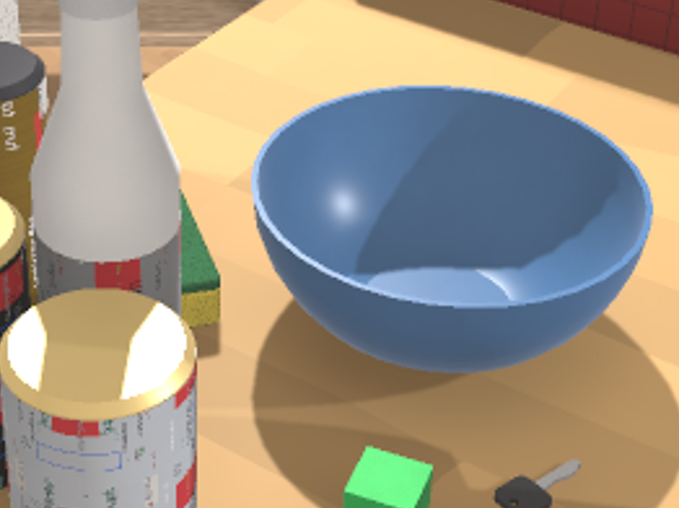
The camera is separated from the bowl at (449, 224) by 0.828 metres.
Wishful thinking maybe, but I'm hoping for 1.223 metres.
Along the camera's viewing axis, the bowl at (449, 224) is 0.828 metres out.
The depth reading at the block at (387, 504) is 0.644 metres.
